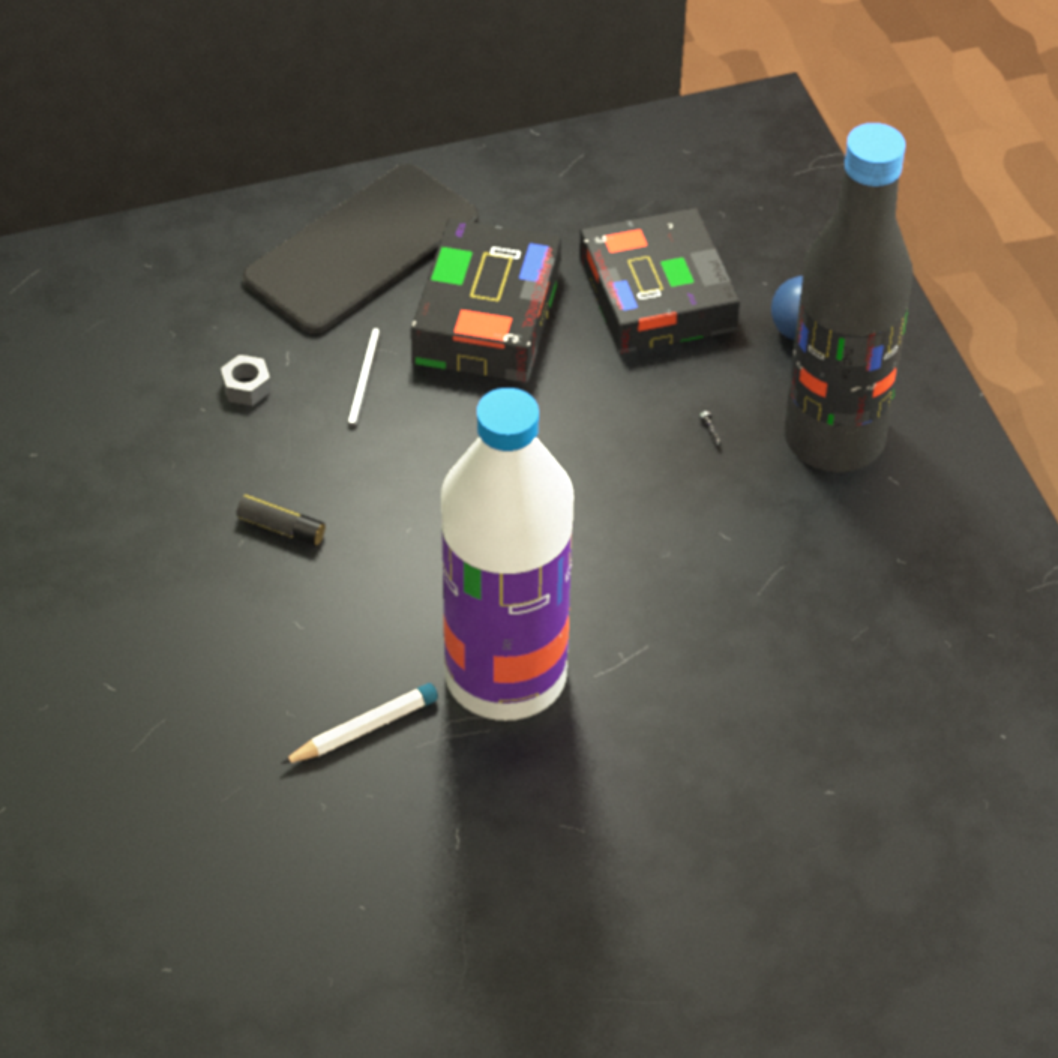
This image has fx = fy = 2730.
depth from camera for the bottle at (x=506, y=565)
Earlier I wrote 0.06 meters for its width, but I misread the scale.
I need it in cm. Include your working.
Real size ~ 6.5 cm
Opposite edges: (443, 554), (571, 554)
Apparent size = 571 - 443 = 128 px
Depth = focal length * real size / apparent size = 2730 * 6.5 / 128 = 138.6 cm
